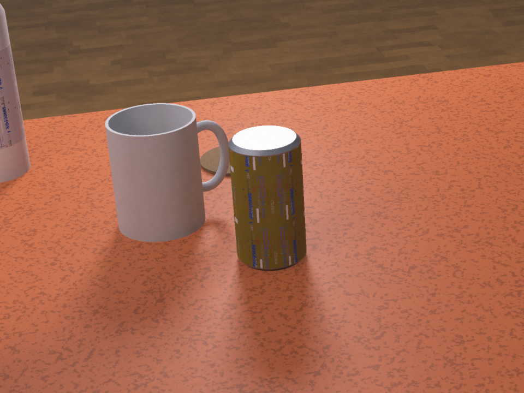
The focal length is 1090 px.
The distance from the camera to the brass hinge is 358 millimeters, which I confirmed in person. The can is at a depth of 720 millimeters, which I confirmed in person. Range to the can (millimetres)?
720 millimeters

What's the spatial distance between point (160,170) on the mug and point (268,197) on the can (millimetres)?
About 95 millimeters

